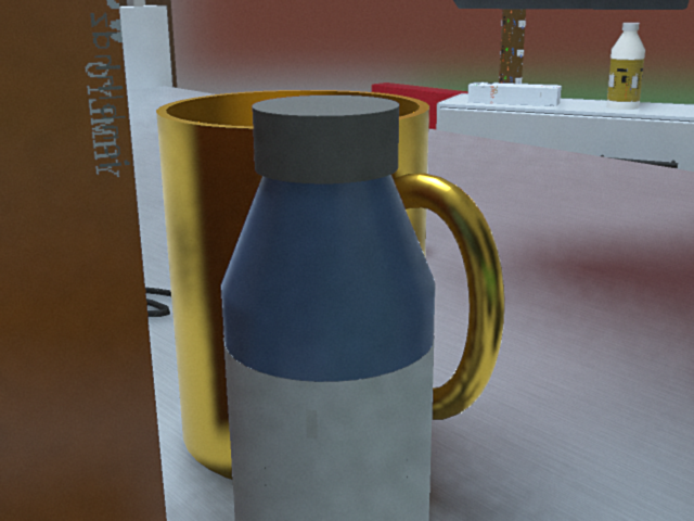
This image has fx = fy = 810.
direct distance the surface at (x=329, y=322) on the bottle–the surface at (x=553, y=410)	0.17 m
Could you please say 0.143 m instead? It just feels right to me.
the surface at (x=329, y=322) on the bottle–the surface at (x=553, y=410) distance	0.17 m
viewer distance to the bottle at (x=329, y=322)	0.156 m
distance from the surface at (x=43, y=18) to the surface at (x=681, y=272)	0.378 m
